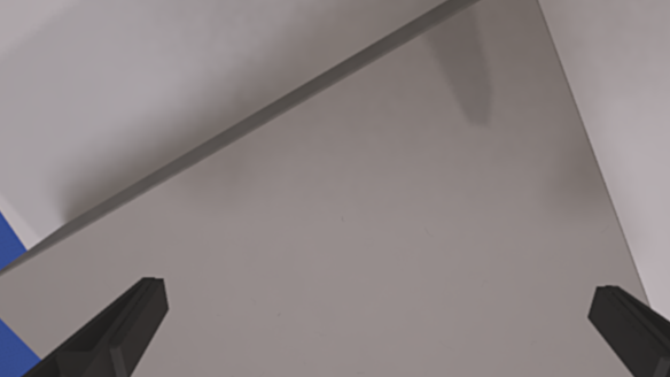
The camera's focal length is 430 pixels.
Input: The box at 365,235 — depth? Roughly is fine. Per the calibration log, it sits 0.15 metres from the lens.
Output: 0.15 metres
